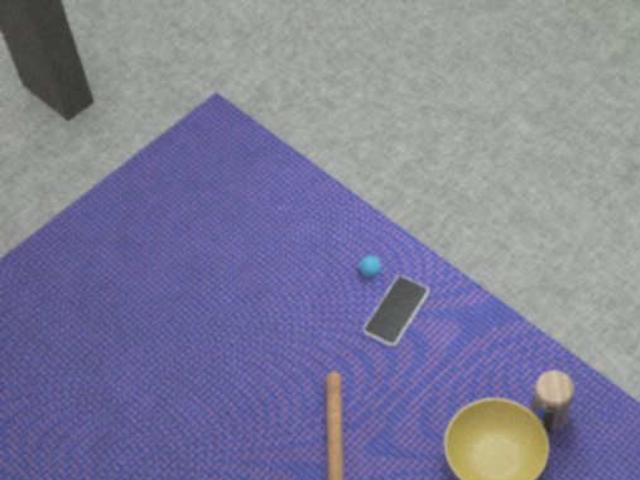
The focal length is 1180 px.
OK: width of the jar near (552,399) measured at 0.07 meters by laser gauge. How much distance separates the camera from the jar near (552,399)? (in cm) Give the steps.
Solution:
Real size ≈ 7.0 cm (given)
Edge pixels: (533, 396), (571, 405)
Apparent size = √((571 - 533)² + (405 - 396)²) = 39 px
Depth = focal length × real size / apparent size = 1180 × 7.0 / 39 = 211.8 cm
